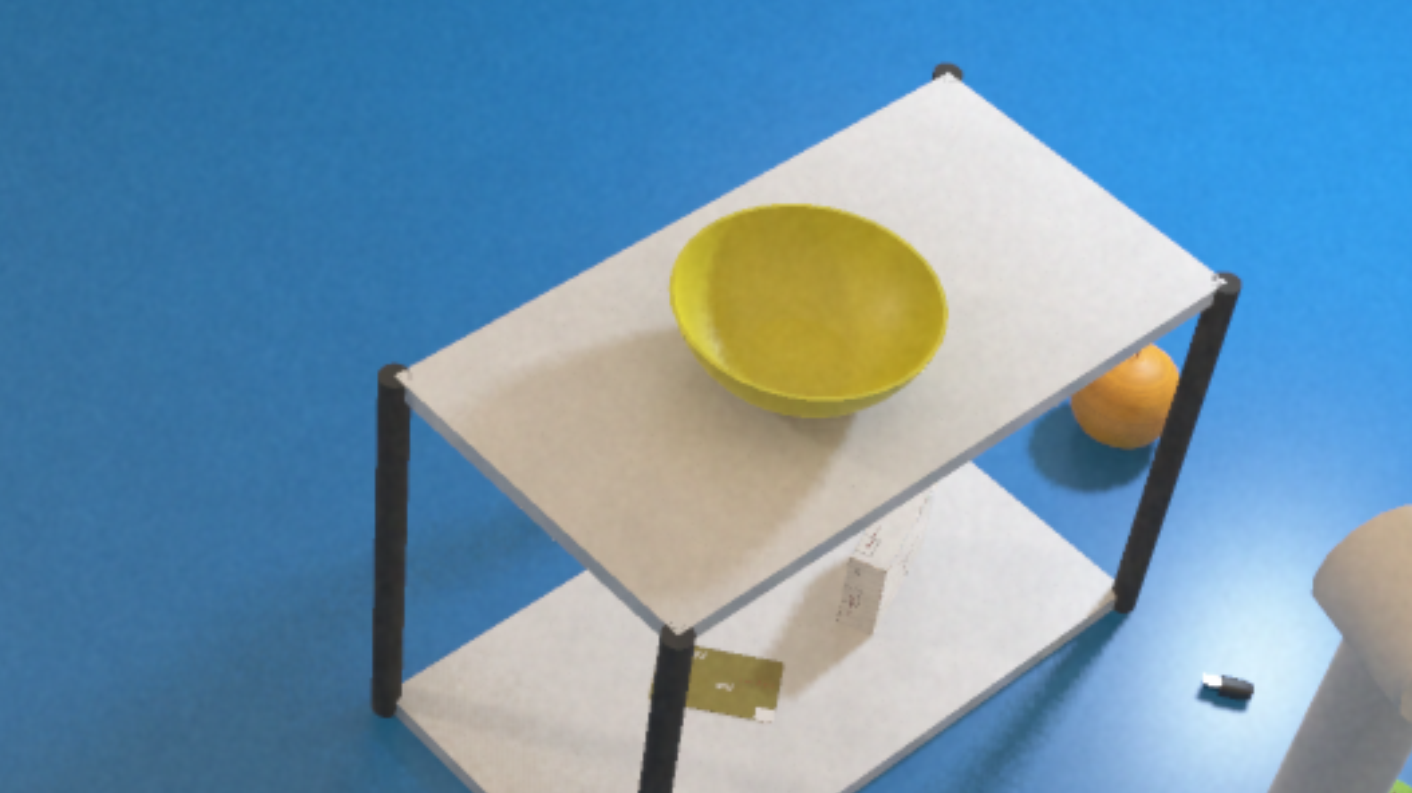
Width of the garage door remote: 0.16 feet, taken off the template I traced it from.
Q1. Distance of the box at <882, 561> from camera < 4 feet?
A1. no

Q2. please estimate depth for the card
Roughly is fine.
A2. roughly 6 feet

